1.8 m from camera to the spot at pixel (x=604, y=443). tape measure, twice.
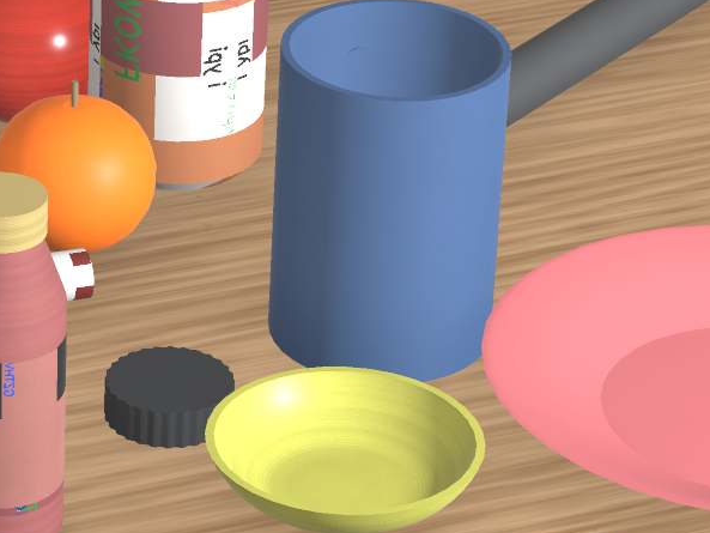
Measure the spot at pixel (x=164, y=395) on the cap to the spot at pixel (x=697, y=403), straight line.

~0.24 m

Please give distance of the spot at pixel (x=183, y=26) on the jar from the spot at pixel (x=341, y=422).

~0.24 m

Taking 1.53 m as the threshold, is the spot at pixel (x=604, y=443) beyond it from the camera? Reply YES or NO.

YES

